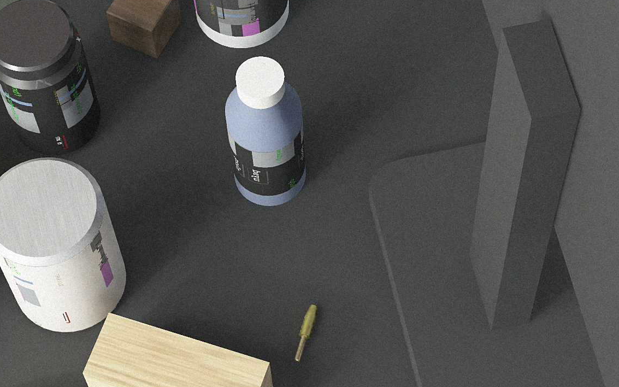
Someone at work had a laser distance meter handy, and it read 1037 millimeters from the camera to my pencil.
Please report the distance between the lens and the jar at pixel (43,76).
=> roughly 1011 millimeters
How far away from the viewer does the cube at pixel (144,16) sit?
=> roughly 1109 millimeters
